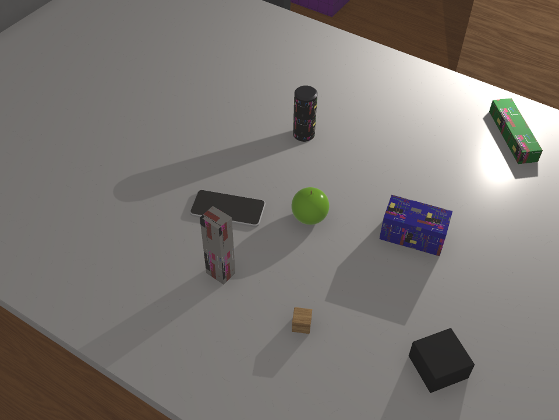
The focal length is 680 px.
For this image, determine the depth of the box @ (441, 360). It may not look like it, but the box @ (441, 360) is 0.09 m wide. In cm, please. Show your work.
Actual span = 9.0 cm (as stated)
Opposite edges: (418, 372), (463, 346)
Apparent span = sqrt((463 - 418)^2 + (372 - 346)^2) = 52 px
Distance = focal length * actual span / apparent span = 680 * 9.0 / 52 = 117.7 cm
